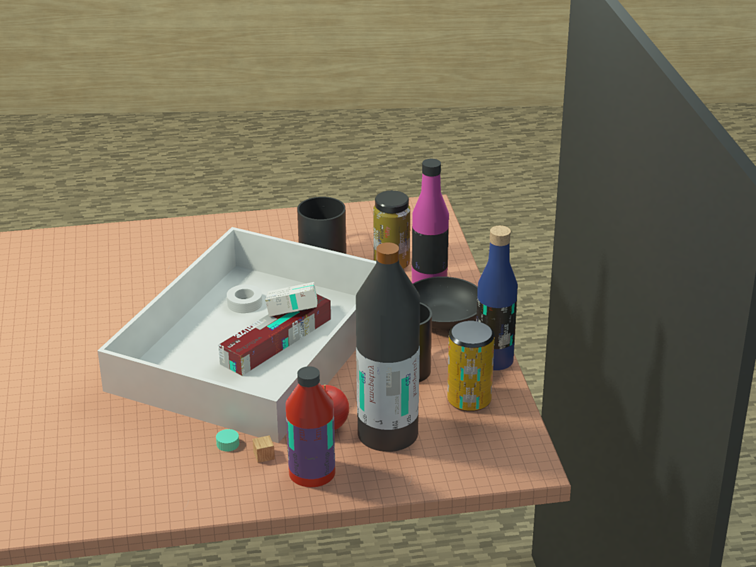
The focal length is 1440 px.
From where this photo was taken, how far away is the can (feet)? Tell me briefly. The scene depth at the can is 6.8 feet.
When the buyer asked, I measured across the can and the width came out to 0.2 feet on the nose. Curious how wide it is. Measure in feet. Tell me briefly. The can measures 0.2 feet across.
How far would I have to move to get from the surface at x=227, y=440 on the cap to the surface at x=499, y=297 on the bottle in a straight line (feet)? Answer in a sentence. Measured in 3D, the distance from the surface at x=227, y=440 on the cap to the surface at x=499, y=297 on the bottle is 1.4 feet.
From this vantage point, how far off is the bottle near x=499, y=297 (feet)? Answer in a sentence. The camera sees the bottle near x=499, y=297 at a depth of 6.6 feet.
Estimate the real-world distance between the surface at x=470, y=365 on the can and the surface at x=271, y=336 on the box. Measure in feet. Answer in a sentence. The distance from the surface at x=470, y=365 on the can to the surface at x=271, y=336 on the box is 1 foot.
